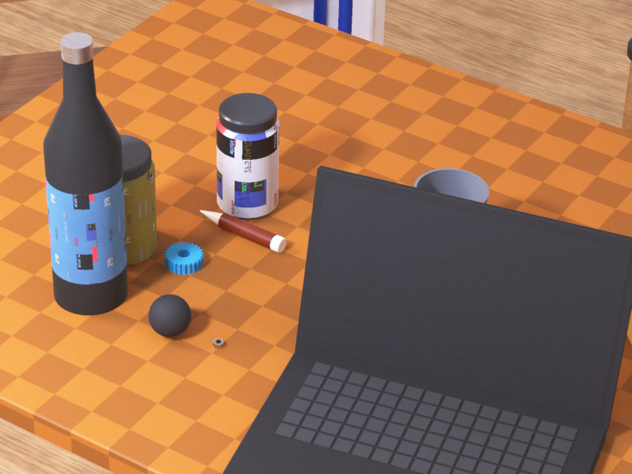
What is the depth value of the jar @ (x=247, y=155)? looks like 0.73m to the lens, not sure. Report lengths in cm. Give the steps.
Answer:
Physical span ≈ 6.6 cm
Endpoints: (216, 155), (278, 155)
Span in the image = 278 - 216 = 62 px
Focal length ≈ 2000 px
Depth = focal length · physical span / span in the image = 2000 · 6.6 / 62 = 212.9 cm
